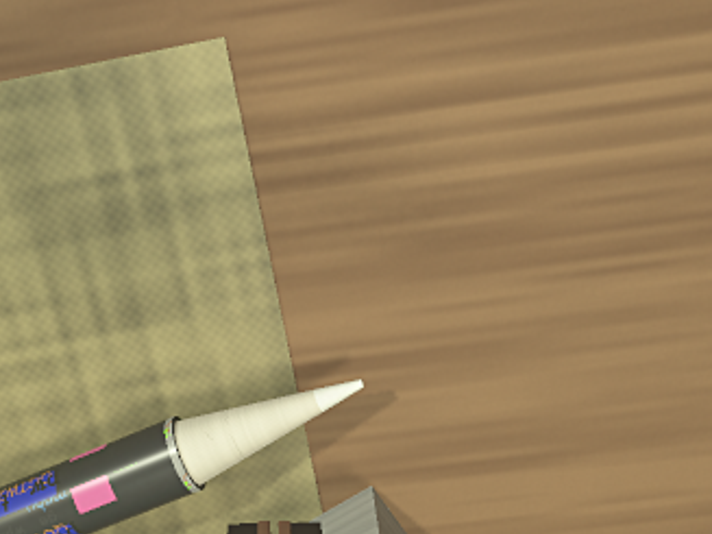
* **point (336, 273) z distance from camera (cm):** 23.4
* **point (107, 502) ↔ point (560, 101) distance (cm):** 12.4
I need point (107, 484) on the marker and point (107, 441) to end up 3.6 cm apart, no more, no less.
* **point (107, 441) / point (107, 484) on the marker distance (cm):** 1.6
